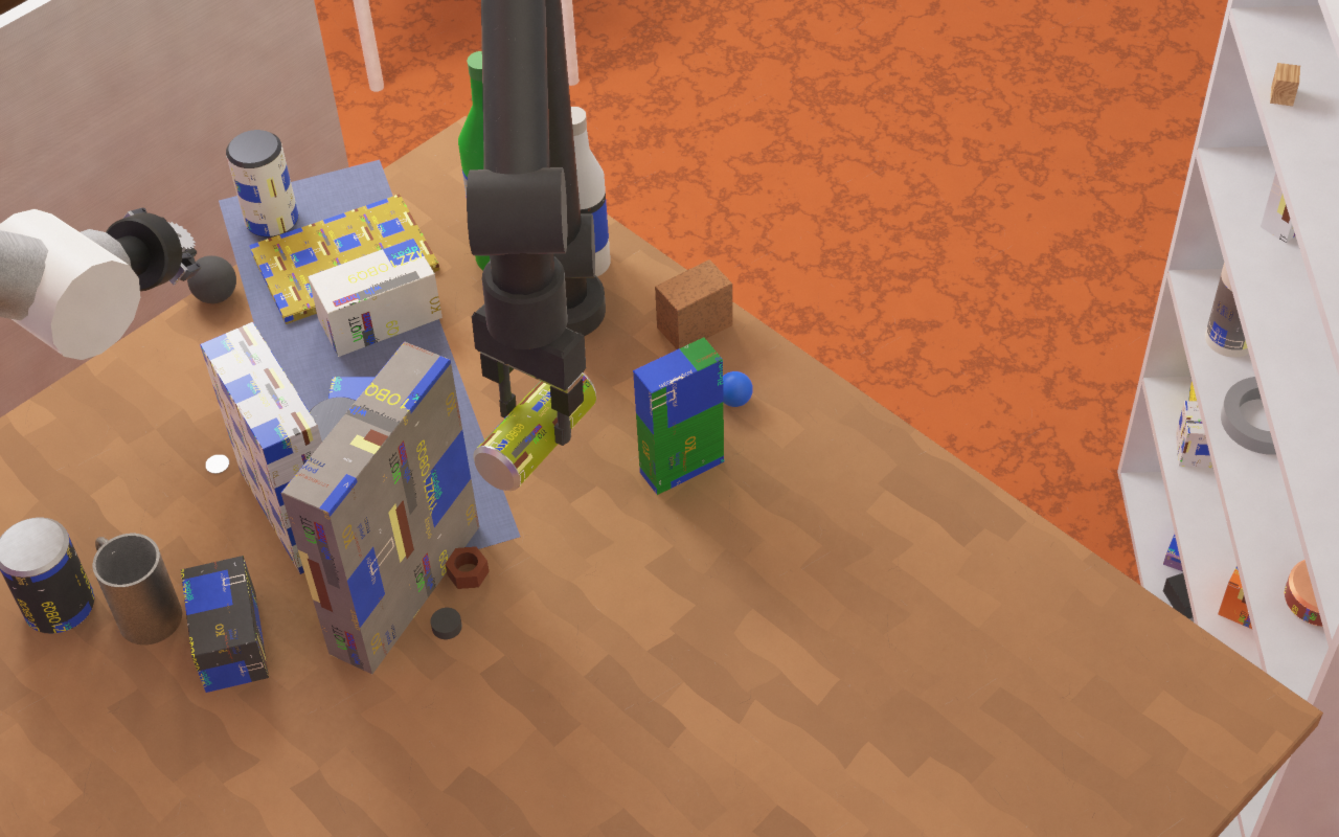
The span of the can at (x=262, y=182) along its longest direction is 13 centimetres.
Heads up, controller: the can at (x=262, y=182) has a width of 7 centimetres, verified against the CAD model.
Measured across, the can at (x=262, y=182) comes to 7 centimetres.
